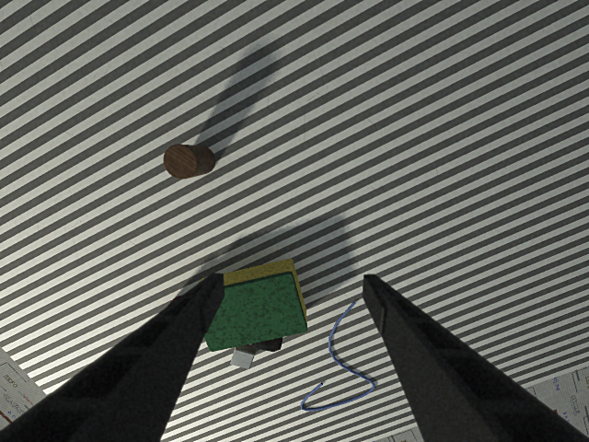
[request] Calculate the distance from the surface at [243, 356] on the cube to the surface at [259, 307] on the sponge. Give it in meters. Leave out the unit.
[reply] 0.077
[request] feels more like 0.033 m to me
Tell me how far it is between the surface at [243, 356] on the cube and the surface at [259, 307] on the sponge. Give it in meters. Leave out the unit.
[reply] 0.077
